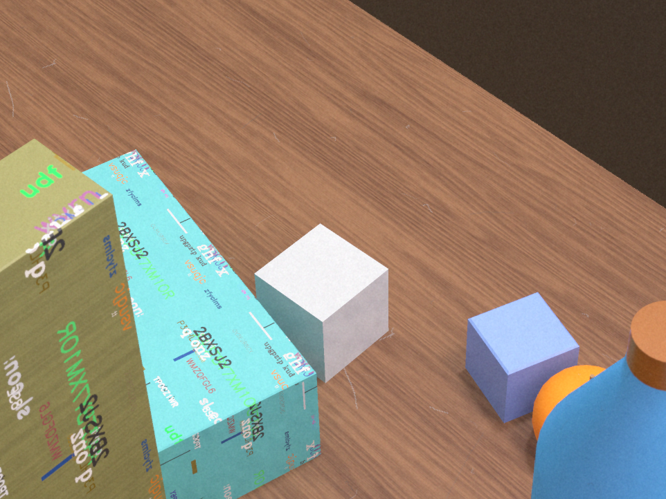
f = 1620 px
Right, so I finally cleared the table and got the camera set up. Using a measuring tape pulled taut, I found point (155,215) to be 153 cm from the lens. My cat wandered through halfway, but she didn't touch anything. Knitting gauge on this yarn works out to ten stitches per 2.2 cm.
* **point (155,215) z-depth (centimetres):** 153
